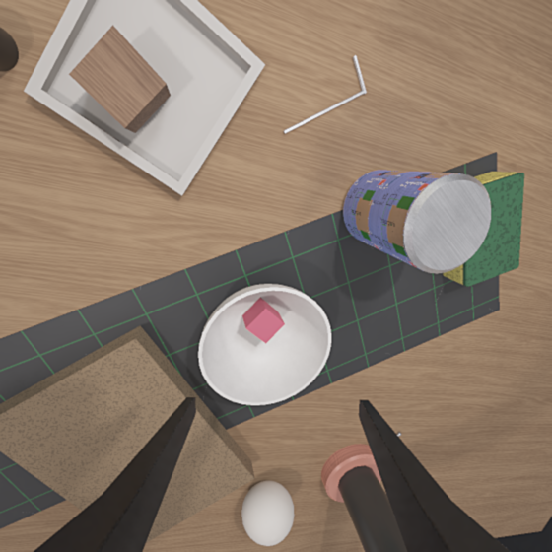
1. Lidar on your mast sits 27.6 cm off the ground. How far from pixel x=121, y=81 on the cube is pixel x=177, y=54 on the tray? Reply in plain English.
Close to 6.2 cm.
